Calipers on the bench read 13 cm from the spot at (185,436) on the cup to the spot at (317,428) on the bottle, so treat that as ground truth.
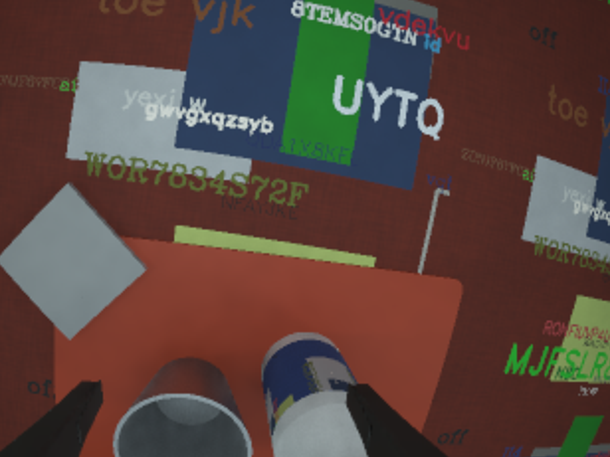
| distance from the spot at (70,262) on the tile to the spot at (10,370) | 10.4 cm |
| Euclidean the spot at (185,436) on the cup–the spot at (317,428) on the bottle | 13 cm |
